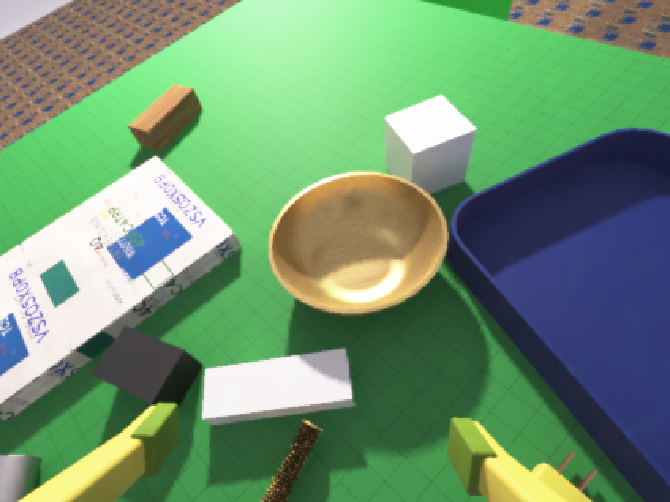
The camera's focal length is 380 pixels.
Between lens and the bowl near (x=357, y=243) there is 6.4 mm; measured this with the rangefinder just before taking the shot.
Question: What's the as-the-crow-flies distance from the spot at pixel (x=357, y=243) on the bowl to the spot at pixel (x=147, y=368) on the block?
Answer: About 198 mm

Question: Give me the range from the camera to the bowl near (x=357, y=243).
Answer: About 339 mm, going by the photo. Is 6.4 mm a typo?

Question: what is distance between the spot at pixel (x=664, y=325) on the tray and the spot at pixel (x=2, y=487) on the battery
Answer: About 459 mm

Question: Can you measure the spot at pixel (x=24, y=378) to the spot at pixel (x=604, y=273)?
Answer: About 459 mm

